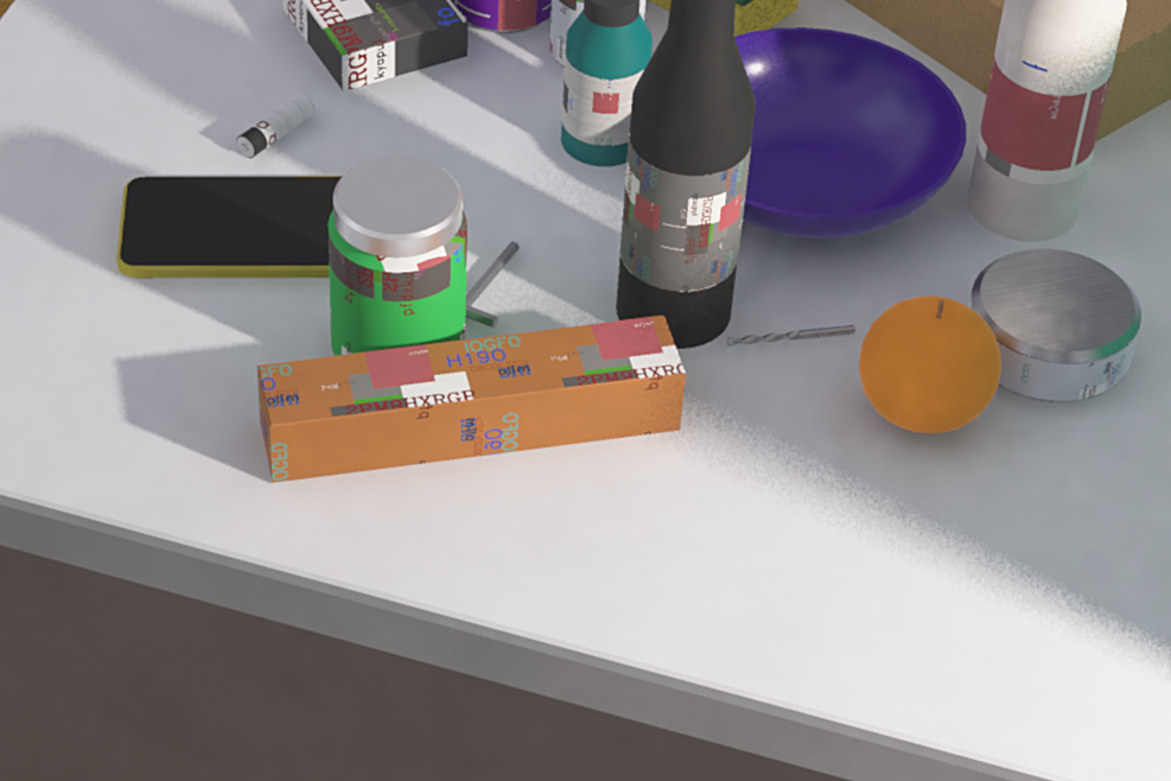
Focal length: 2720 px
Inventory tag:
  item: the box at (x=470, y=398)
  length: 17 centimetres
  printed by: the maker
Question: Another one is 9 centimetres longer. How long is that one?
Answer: That would be 26 centimetres.

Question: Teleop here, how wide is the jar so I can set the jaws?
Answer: 5 centimetres wide.

